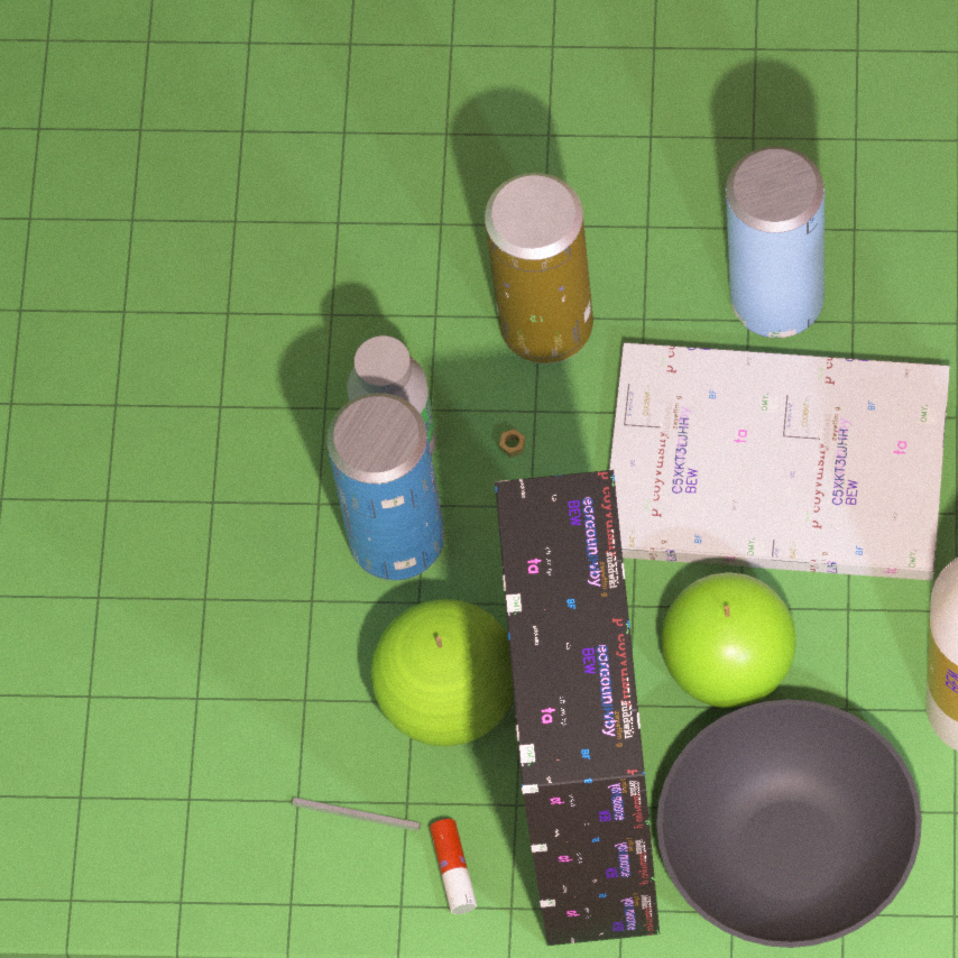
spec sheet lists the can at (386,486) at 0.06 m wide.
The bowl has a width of 0.16 m.
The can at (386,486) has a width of 0.06 m.
